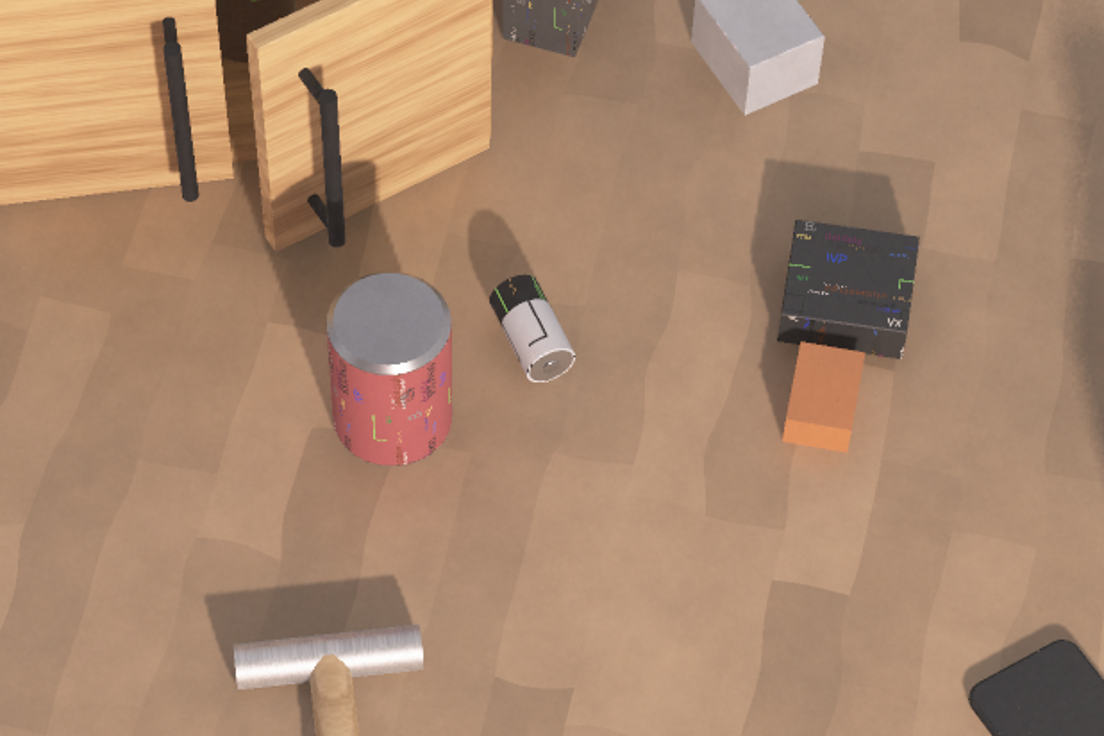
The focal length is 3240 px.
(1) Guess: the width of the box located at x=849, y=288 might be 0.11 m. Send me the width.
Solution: 0.08 m.
